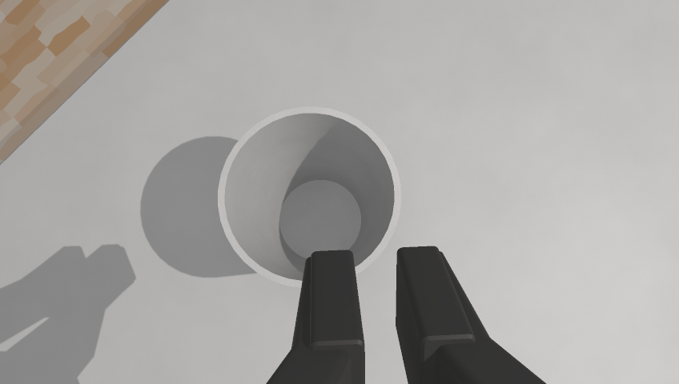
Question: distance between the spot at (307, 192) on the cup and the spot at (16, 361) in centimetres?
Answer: Around 20.1cm.

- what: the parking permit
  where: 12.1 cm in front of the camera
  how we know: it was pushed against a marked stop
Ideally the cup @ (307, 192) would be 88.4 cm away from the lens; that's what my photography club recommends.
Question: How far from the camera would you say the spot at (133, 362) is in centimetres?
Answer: That's 33cm.

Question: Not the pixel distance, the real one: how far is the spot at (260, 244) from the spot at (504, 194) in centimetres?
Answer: Looks like 15.9cm.

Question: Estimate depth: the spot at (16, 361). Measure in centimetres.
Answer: The depth is 33.1cm.

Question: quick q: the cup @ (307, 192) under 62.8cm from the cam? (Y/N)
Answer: Y

